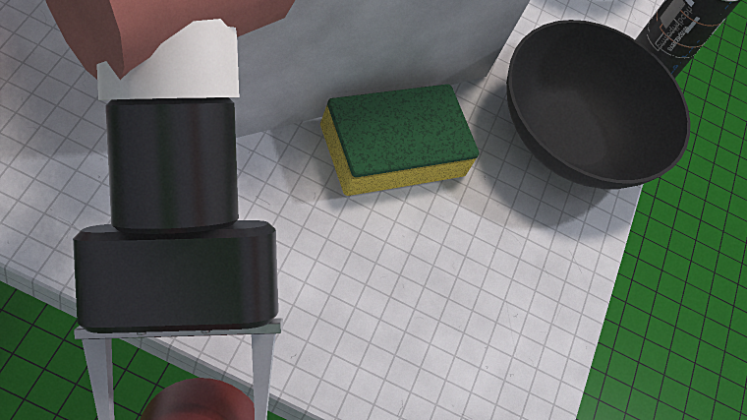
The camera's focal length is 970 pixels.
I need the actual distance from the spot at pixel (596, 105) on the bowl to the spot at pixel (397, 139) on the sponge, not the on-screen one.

22 cm.

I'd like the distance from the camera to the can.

84.6 cm.

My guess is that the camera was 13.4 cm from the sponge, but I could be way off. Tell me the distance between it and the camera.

77.4 cm.

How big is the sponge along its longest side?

11.6 cm.

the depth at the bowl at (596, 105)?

89.5 cm.

